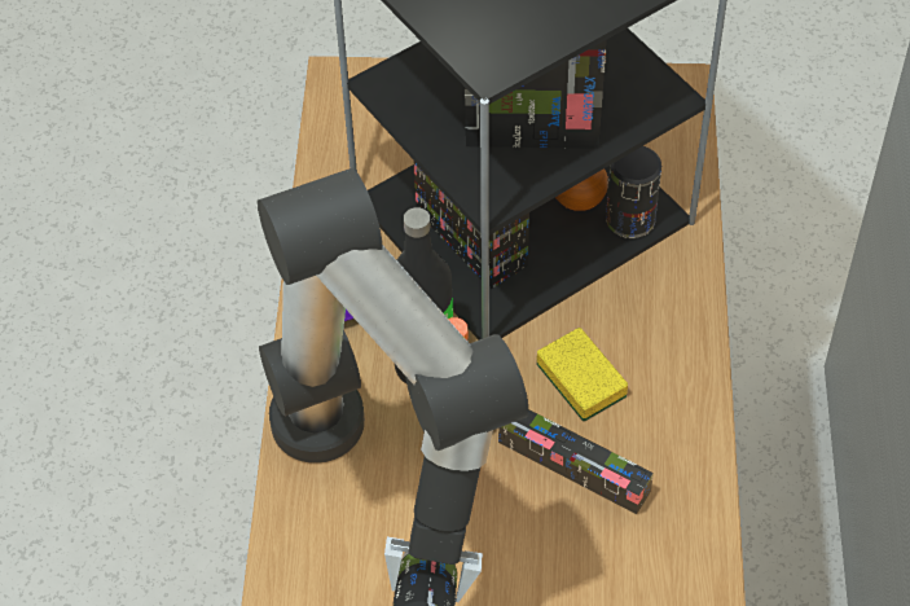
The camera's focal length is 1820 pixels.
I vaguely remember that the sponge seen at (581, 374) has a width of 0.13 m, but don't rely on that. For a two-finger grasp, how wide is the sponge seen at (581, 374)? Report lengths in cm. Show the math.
Distance ~ 226.3 cm
Edge pixels: (559, 392), (604, 355)
Size in pixels = sqrt((604 - 559)**2 + (392 - 355)**2) = 58 px
Actual size = distance * size in pixels / focal length = 226.3 * 58 / 1820 = 7.2 cm
